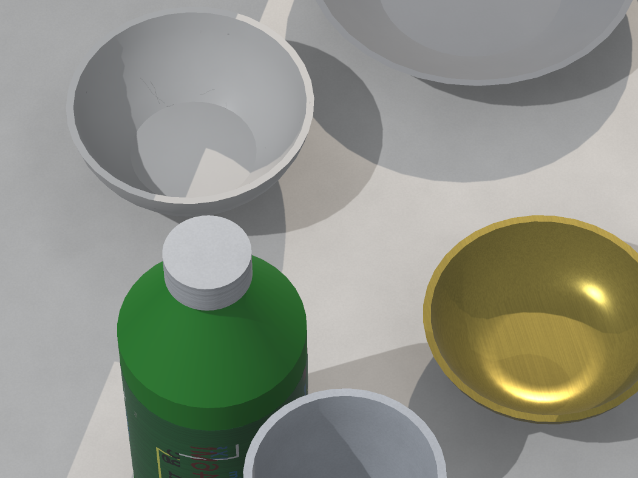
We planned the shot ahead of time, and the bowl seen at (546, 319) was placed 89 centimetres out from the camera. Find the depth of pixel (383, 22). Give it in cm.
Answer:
95.8 cm.
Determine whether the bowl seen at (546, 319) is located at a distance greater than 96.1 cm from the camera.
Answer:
No.
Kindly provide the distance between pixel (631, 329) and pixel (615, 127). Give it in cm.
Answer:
8.8 cm.
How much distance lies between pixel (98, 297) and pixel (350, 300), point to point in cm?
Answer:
8.3 cm.
